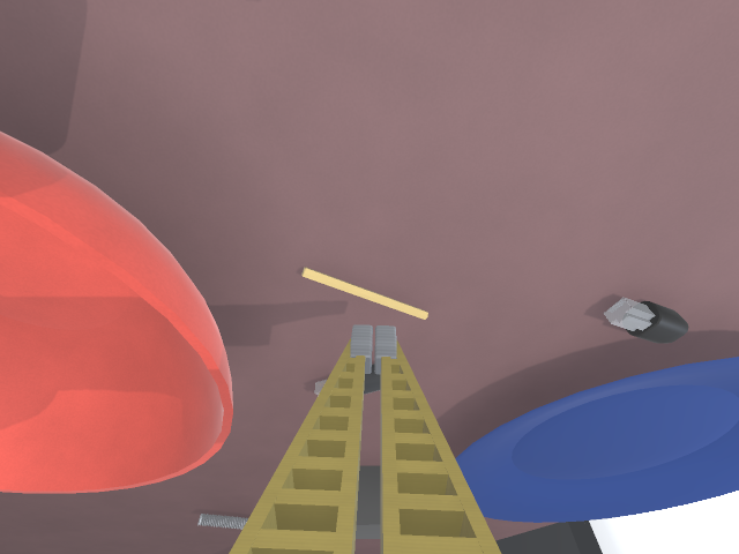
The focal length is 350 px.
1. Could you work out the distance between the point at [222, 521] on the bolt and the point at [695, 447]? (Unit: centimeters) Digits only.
41.3
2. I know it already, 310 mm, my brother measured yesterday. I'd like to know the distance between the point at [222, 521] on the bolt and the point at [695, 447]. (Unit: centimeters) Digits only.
31
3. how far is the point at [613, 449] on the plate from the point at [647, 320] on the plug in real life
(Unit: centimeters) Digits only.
13
